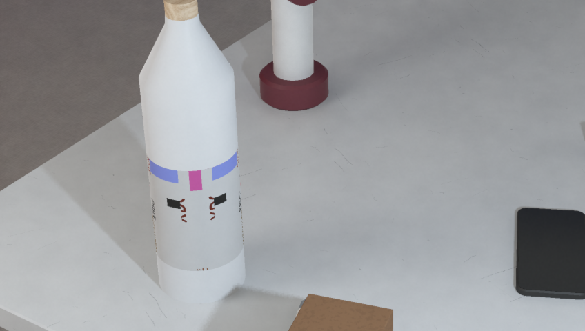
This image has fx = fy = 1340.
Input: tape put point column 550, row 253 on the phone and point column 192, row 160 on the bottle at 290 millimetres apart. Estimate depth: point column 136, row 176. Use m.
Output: 1.14 meters
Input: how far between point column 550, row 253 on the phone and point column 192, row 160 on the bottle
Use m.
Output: 0.29 meters
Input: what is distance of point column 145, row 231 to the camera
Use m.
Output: 1.07 meters
